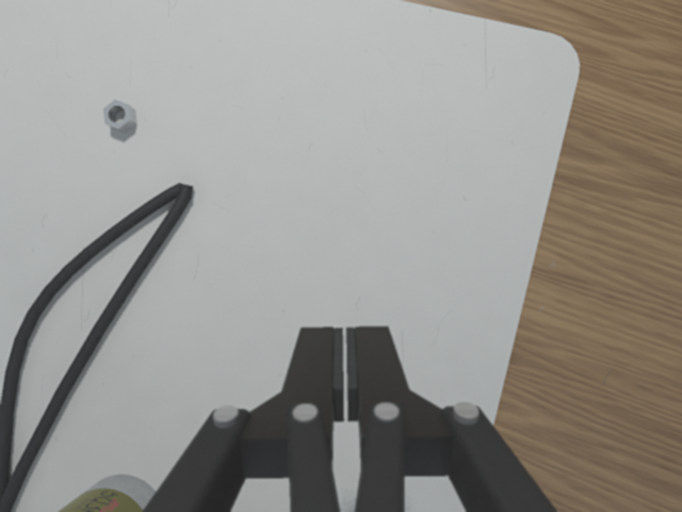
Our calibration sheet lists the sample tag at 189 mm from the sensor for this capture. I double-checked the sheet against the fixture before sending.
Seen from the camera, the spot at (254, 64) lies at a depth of 227 mm.
